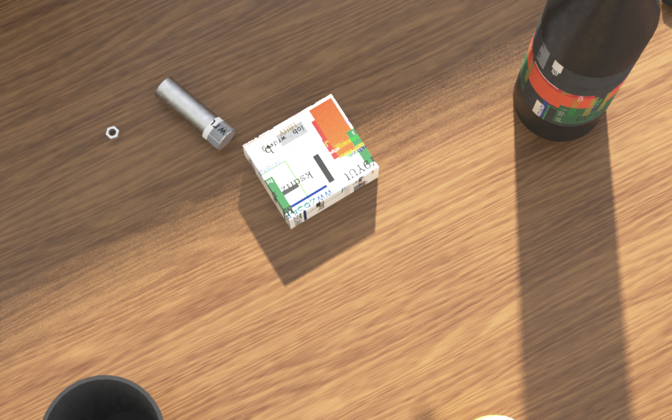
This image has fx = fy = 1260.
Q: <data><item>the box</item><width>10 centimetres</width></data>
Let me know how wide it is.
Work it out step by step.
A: Actual span = 10.0 cm (as stated)
So the width is 10.0 cm.
